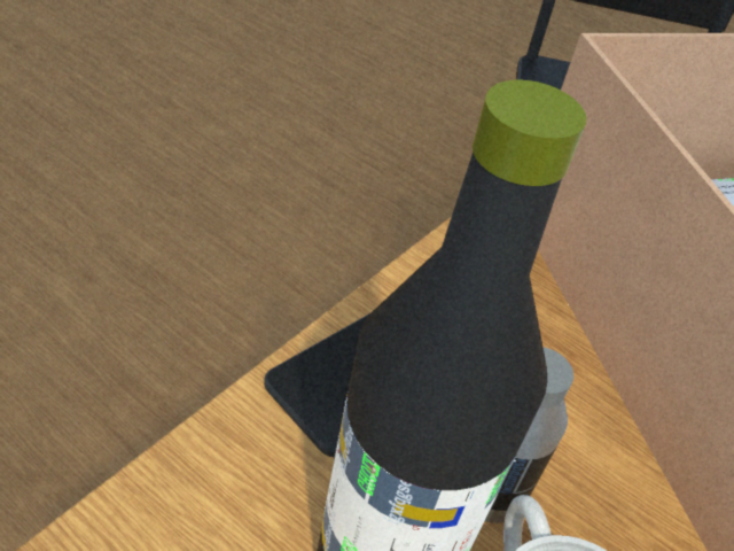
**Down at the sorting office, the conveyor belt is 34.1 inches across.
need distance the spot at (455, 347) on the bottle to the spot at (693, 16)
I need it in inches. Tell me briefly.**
They're about 69.5 inches apart.

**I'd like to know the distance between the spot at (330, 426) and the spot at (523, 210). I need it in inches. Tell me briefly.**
Roughly 11.3 inches in a straight line.

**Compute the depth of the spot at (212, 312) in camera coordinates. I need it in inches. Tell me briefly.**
I'd estimate 70.8 inches.

